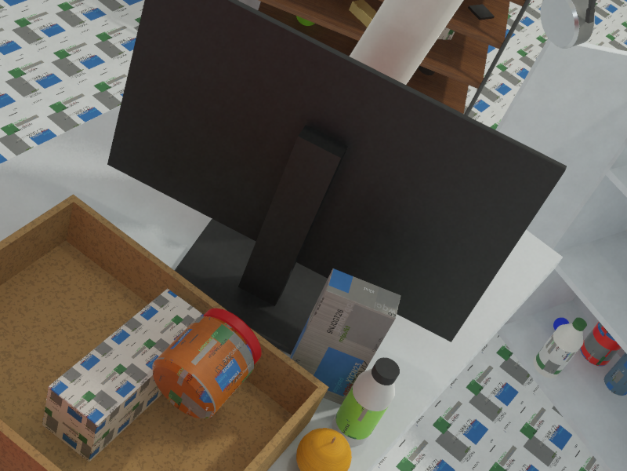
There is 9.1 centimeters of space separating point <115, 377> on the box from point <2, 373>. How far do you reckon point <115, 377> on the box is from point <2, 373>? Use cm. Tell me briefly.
It's 9.1 centimeters.
